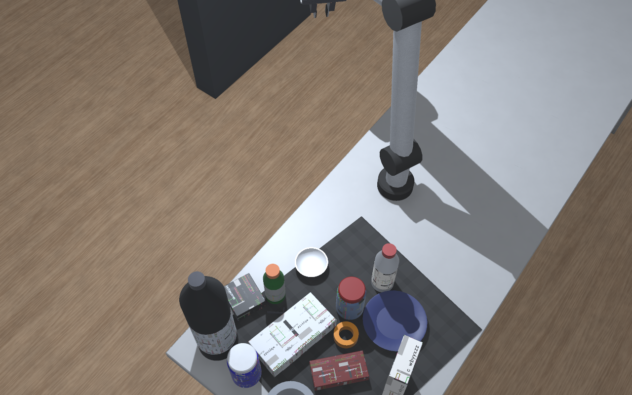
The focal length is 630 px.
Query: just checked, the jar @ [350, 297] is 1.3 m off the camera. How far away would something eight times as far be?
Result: Going by the figure you gave, it's 10.4 m.
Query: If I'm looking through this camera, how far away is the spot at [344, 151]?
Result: That's 2.47 m.
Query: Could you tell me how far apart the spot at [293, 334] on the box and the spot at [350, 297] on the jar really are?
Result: Straight line: 0.15 m.
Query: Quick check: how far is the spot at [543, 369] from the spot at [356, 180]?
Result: I get 0.95 m.
